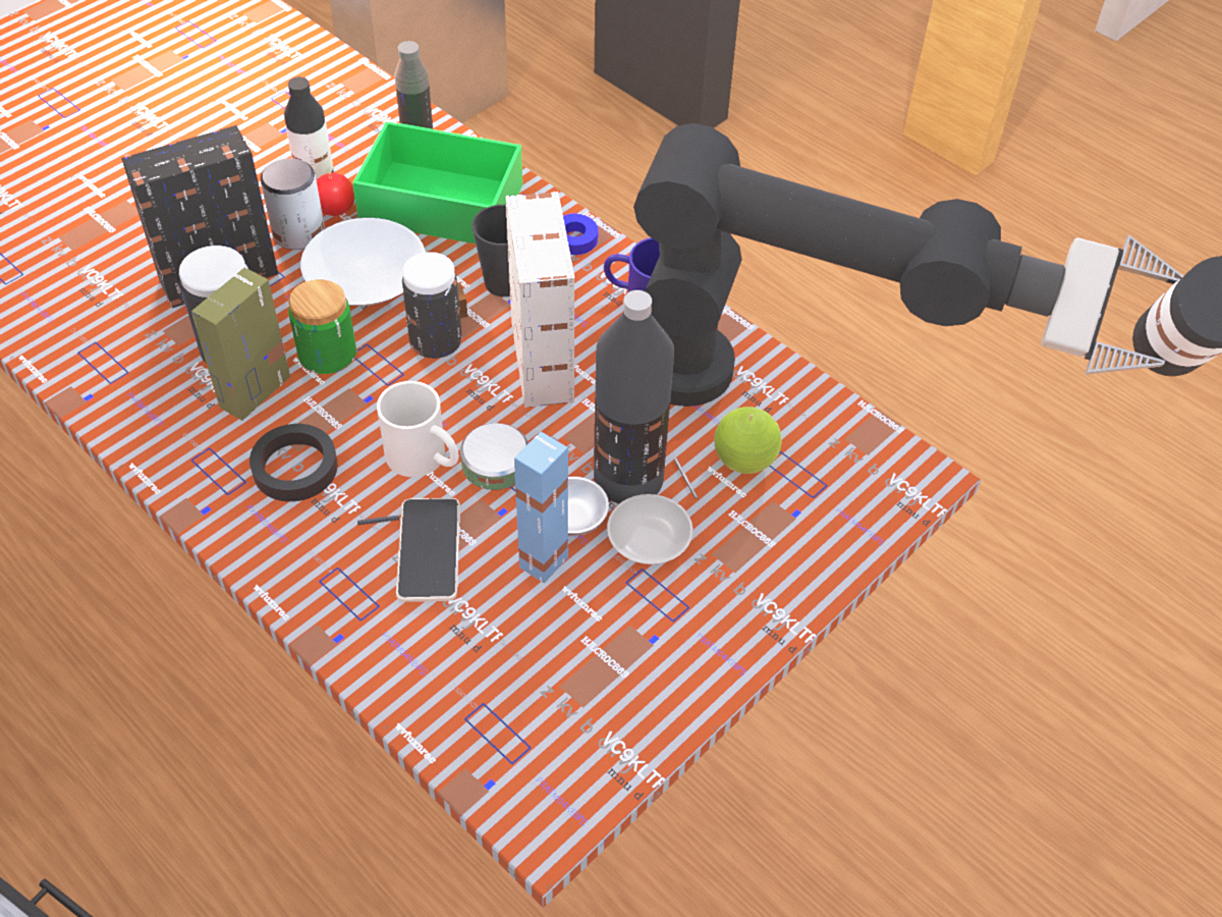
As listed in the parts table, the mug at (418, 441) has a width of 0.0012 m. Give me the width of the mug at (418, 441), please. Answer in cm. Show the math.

0.0012 m can't be right, so I'll go by the picture.
Distance from the camera: about 173.2 cm
Opposite edges: (382, 438), (441, 419)
Size in the image = sqrt((441 - 382)^2 + (438 - 419)^2) = 62 px
Focal length: about 1440 px
True size = distance from the camera * size in the image / focal length = 173.2 * 62 / 1440 = 7.5 cm
